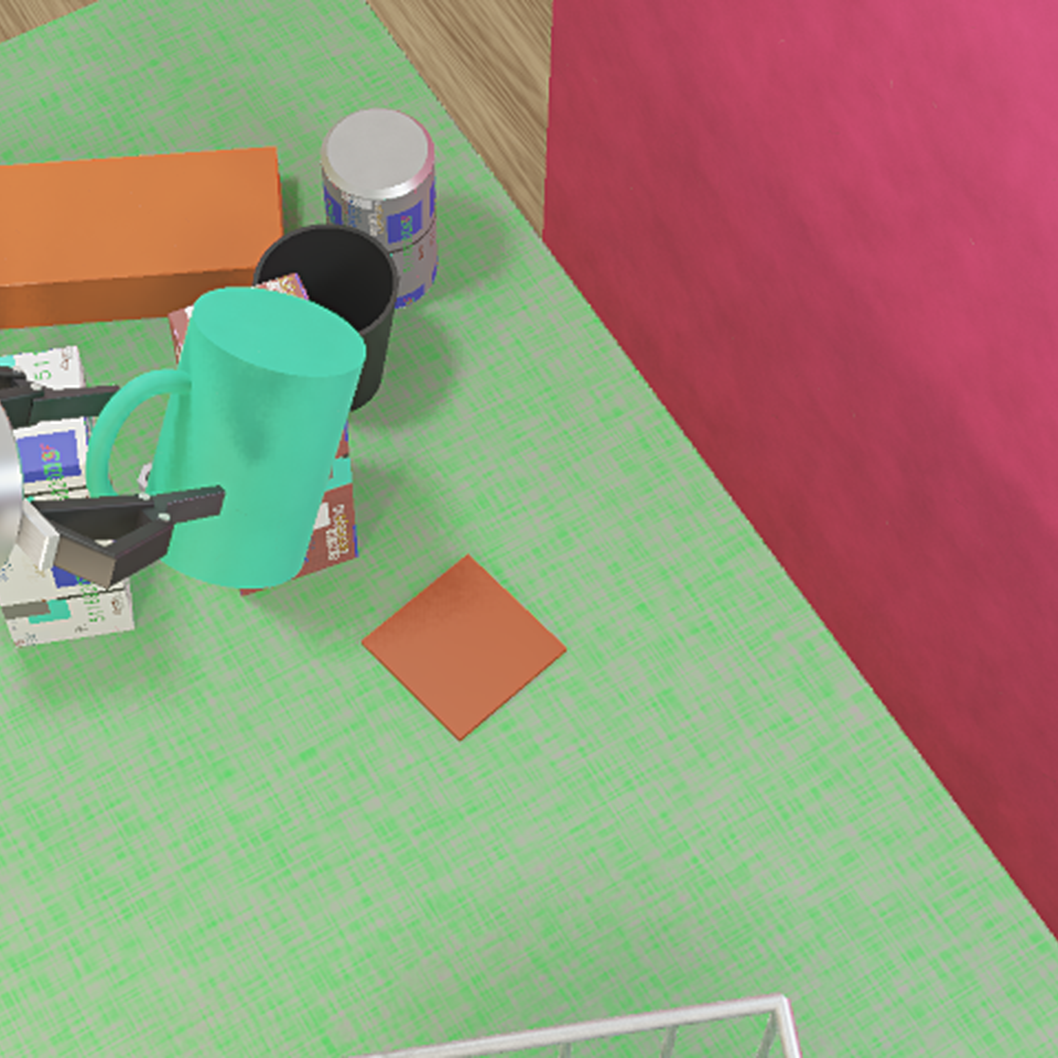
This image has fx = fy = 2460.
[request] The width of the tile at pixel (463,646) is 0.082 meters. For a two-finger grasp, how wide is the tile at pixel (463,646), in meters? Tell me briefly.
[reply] From what you told me, 0.082 meters.
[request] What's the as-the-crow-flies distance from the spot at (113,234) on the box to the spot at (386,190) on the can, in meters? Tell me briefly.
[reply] 0.184 meters
